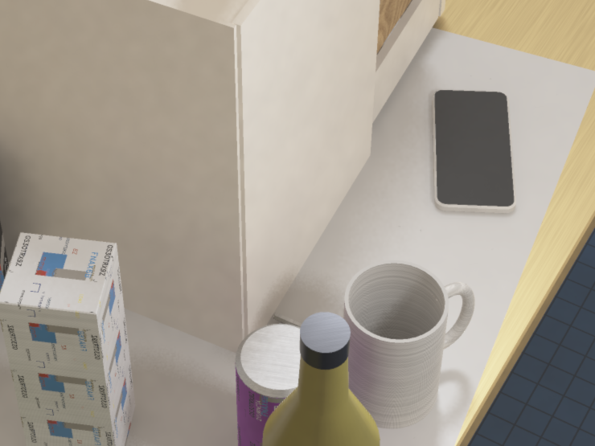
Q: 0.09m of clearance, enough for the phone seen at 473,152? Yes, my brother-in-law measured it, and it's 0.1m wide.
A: no
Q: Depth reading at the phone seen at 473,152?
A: 1.95m
